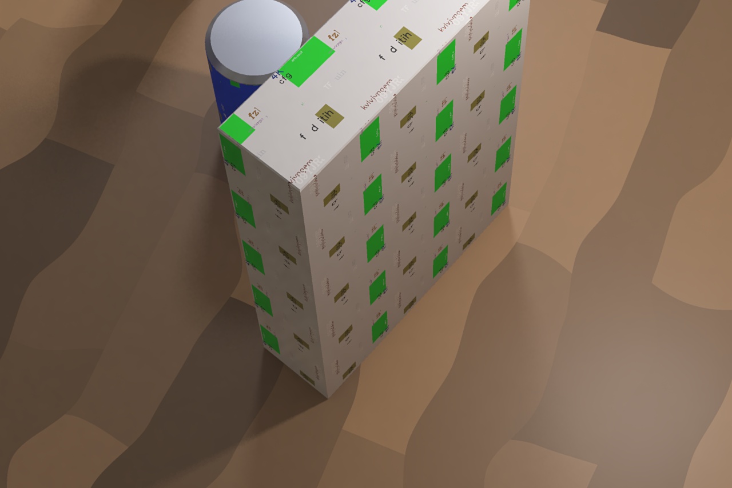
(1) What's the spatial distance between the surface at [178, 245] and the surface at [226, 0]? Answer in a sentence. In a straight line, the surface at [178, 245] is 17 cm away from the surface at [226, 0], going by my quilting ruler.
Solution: The Euclidean distance from the surface at [178, 245] to the surface at [226, 0] measures 17 cm.
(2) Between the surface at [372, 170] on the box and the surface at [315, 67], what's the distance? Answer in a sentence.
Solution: Taking depth into account, the surface at [372, 170] on the box and the surface at [315, 67] are 5.6 cm apart.
